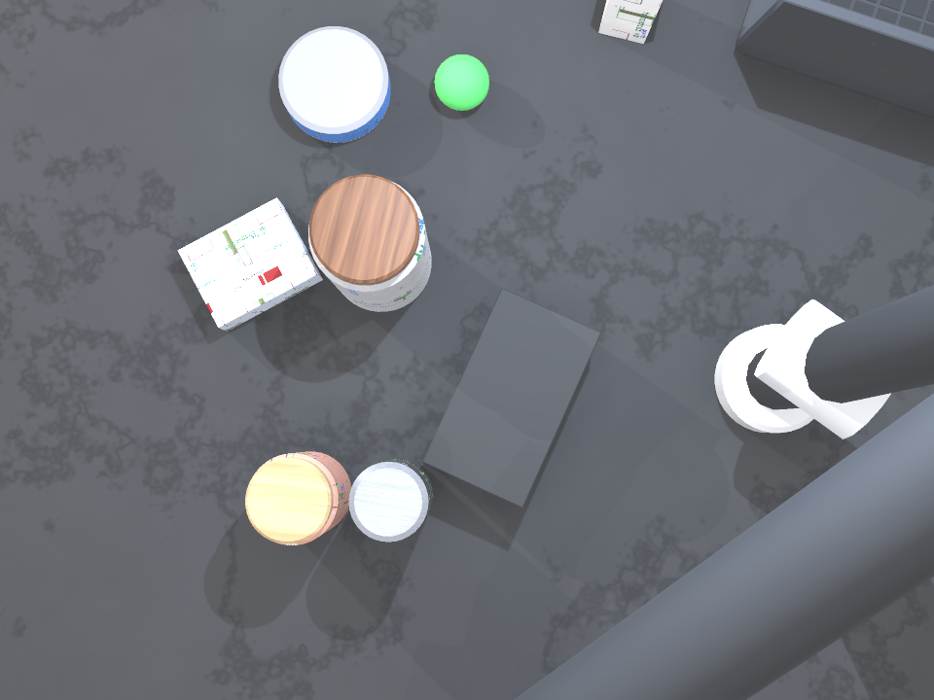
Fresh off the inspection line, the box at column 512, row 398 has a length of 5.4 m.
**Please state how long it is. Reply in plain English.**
I think there's been a mix-up: it looks like 5.4 inches, not 5.4 m.

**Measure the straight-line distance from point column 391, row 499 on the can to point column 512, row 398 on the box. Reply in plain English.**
Just about 5 inches.

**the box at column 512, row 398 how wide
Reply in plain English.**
3.1 inches

